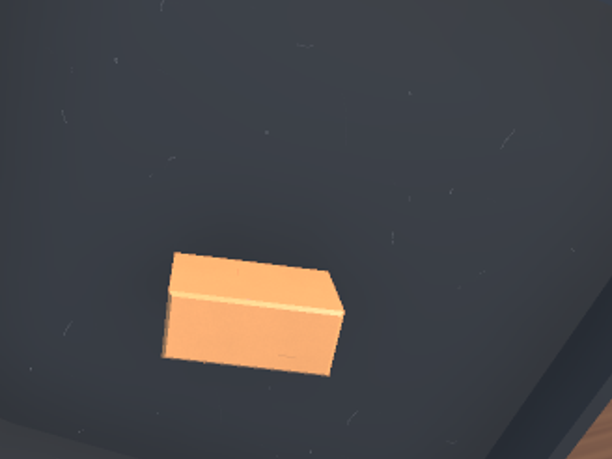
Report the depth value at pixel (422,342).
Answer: 249 mm, roughly.
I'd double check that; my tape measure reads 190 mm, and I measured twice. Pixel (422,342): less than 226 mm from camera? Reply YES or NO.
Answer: YES
